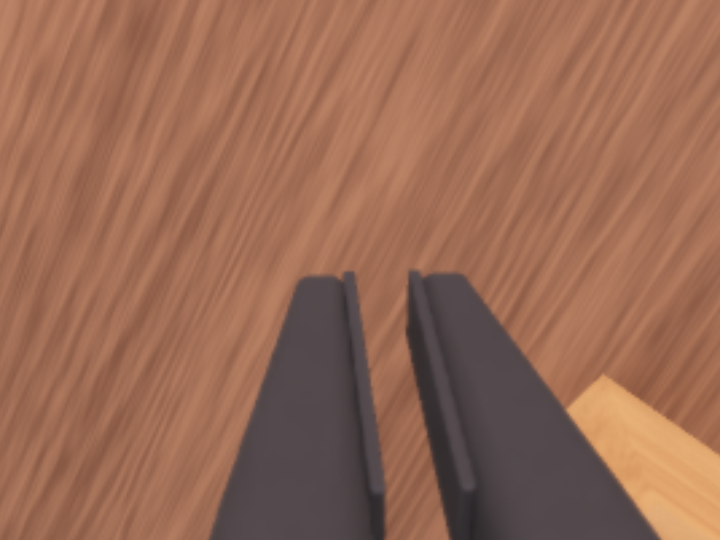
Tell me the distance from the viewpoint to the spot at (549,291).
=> approximately 21.5 cm
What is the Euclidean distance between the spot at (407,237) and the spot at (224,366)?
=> approximately 5 cm
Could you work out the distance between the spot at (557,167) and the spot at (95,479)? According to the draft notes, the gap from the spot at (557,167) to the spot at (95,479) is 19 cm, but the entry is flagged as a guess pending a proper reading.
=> approximately 12.7 cm
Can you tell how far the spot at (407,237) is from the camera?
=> approximately 20.8 cm
